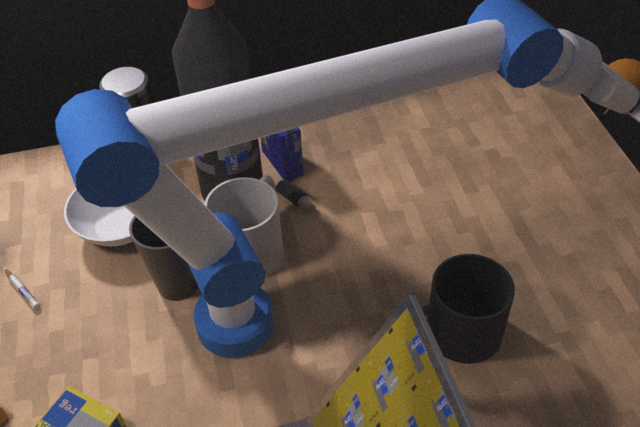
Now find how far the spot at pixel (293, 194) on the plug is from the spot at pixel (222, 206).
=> roughly 113mm
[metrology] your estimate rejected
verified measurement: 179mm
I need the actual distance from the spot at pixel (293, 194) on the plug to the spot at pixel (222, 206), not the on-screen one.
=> I get 179mm.
